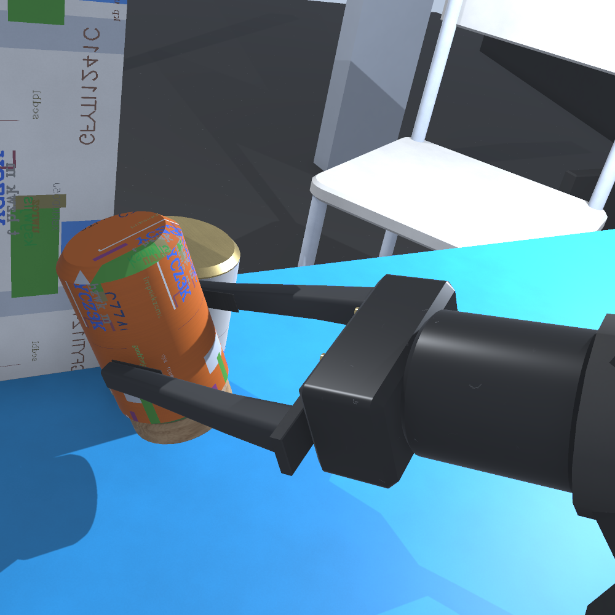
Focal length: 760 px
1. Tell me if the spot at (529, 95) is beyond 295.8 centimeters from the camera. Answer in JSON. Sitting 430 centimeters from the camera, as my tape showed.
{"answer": true}
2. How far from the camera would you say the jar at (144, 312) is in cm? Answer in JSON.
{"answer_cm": 37.5}
